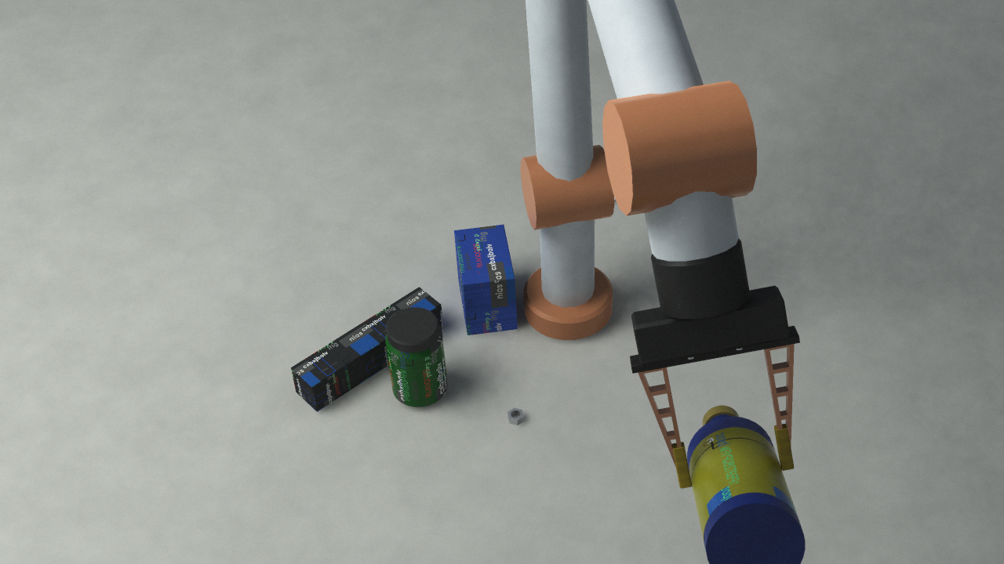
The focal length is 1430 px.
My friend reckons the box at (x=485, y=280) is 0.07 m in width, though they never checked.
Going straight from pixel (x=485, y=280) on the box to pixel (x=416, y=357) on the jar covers 0.14 m.
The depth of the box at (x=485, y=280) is 1.58 m.
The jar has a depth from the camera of 1.5 m.
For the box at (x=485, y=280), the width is 0.06 m.
